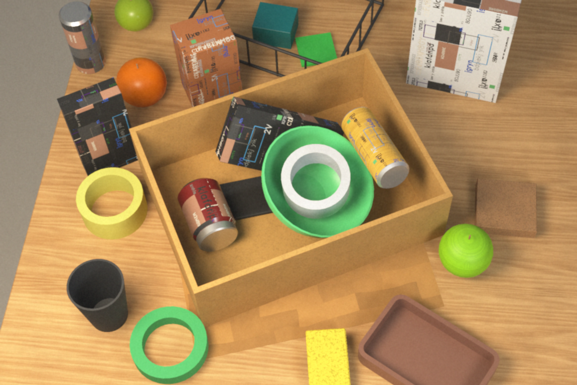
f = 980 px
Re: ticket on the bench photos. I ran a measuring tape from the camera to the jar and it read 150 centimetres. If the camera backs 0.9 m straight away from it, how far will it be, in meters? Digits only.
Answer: 2.4
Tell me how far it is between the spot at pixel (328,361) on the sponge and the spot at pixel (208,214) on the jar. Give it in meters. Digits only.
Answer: 0.29
